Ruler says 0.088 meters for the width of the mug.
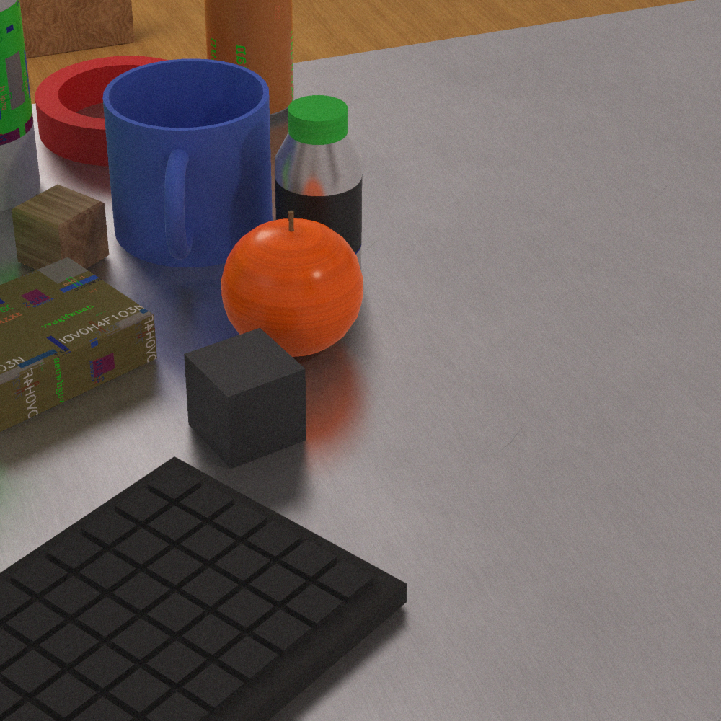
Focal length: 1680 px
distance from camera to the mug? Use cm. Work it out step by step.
Real size ≈ 8.8 cm (from the question)
Edges: (108, 167), (270, 158)
Size in pixels = √((270 - 108)² + (167 - 158)²) = 162 px
Distance = focal length · real size / size in pixels = 1680 · 8.8 / 162 = 91.3 cm
